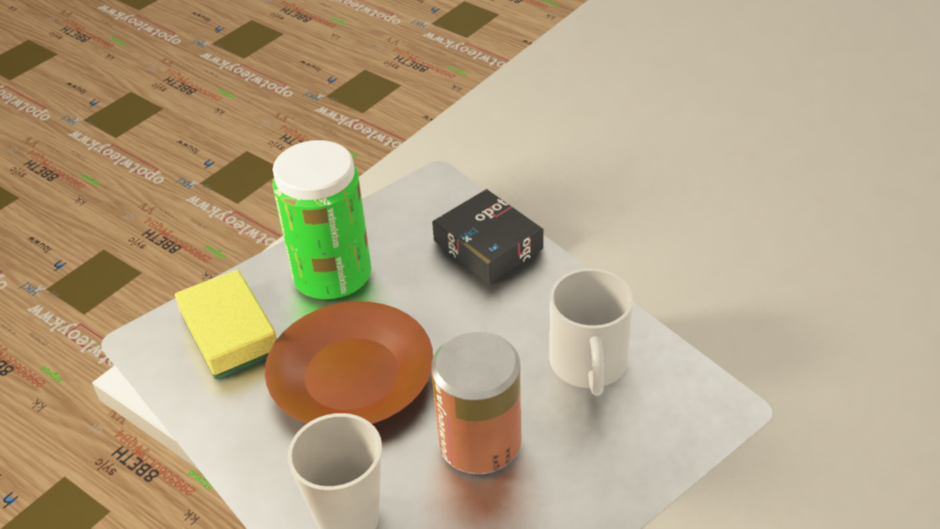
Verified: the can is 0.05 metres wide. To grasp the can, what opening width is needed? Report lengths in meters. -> 0.05 metres
